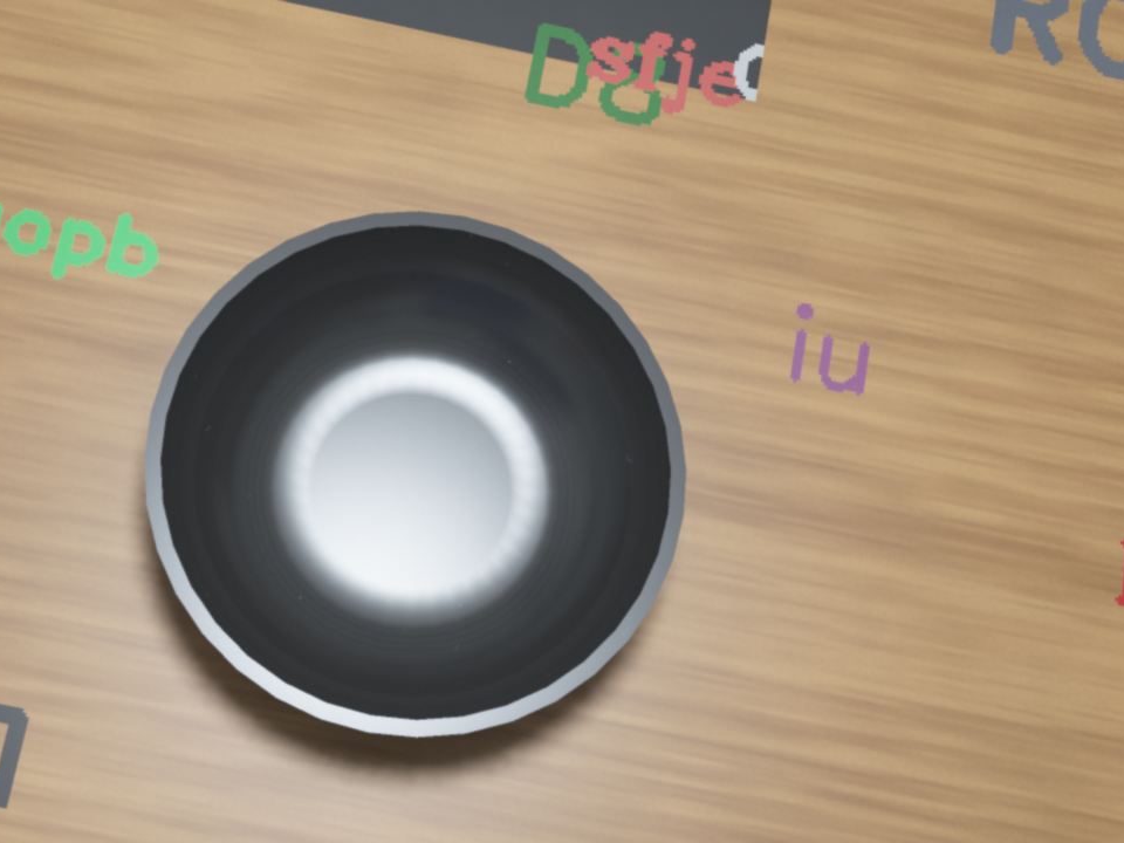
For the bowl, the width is 103 mm.
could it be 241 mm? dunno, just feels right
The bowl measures 103 mm across.
